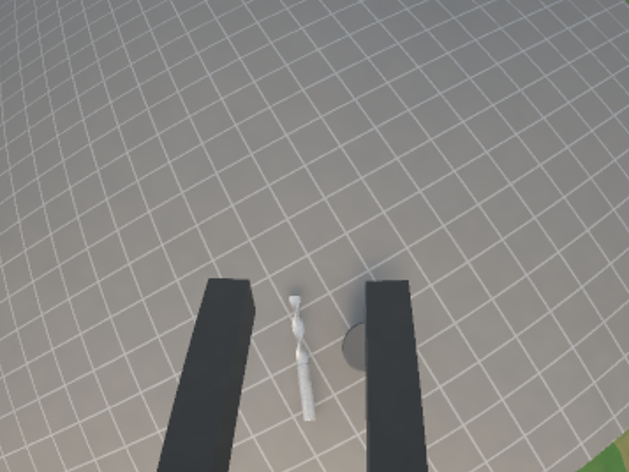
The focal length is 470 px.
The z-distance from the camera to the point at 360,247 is 0.301 metres.
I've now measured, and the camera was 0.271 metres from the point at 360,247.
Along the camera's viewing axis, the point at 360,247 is 0.271 metres out.
